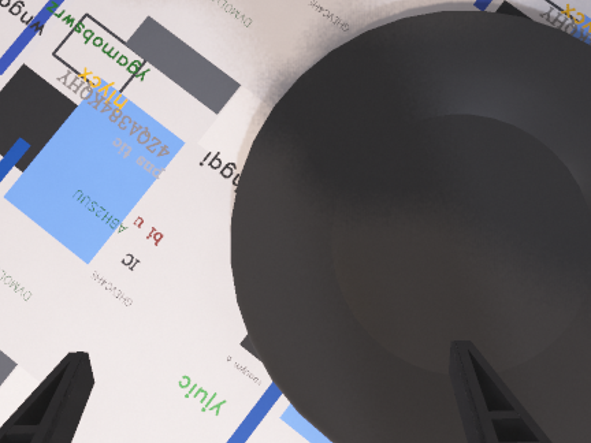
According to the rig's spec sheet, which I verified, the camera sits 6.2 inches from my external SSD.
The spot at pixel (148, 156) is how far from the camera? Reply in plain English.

The camera depth at the spot at pixel (148, 156) is 13.8 inches.

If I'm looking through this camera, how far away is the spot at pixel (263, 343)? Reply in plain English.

The distance from the camera to the spot at pixel (263, 343) is 12.7 inches.

